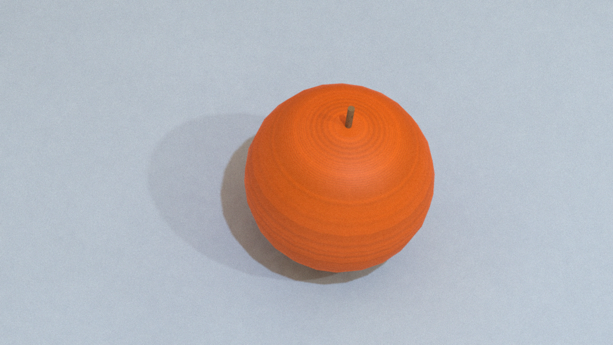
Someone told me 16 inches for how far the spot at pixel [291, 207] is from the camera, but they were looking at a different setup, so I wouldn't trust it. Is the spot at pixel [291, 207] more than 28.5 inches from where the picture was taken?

no

